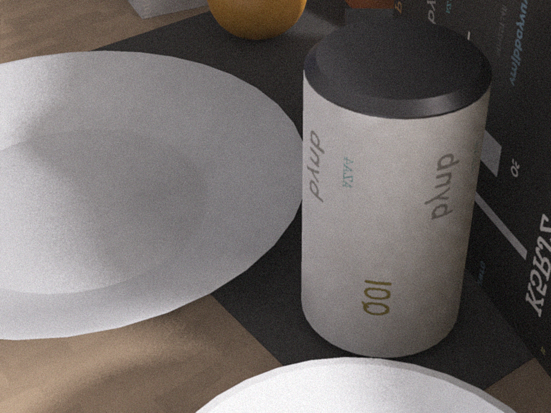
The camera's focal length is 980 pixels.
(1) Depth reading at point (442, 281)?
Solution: 37.4 centimetres
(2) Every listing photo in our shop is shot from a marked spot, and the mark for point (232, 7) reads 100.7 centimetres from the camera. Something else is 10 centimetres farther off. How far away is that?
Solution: 110.7 centimetres
